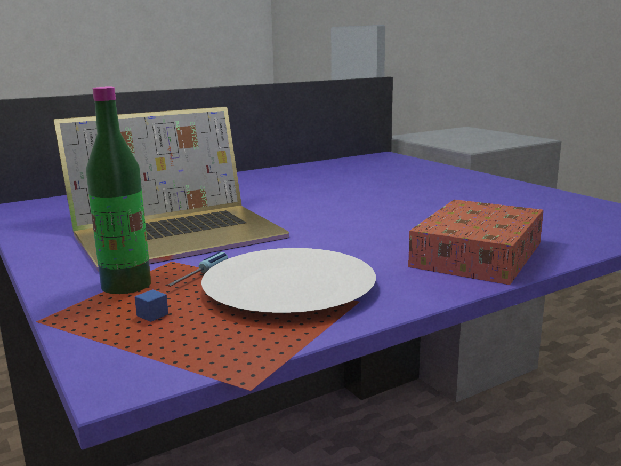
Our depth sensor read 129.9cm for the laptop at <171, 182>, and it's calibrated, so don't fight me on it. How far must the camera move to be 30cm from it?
99.9cm.
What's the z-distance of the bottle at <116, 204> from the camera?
About 89.3cm.
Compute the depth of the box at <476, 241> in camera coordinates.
About 94.7cm.
